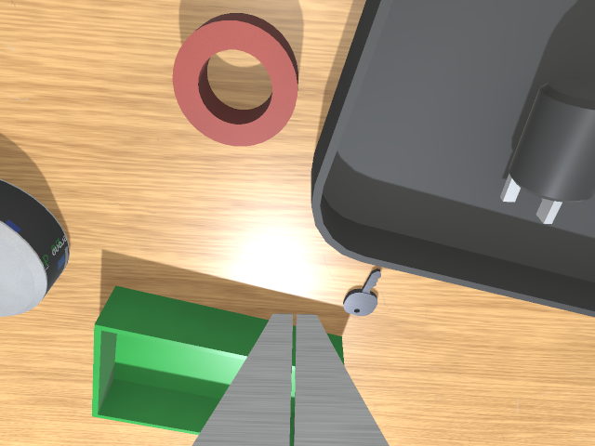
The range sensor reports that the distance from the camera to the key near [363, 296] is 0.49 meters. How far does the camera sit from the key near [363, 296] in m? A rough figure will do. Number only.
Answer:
0.49
